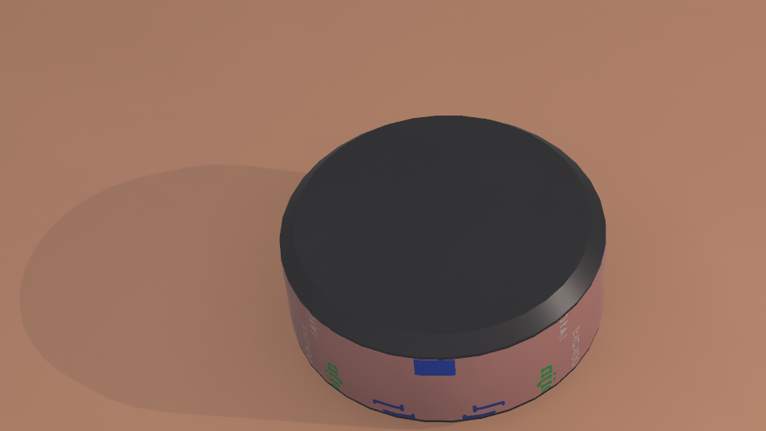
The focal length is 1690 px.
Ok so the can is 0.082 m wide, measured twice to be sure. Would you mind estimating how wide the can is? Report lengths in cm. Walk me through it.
Real size ~ 8.2 cm (given)
So the width is 8.2 cm.
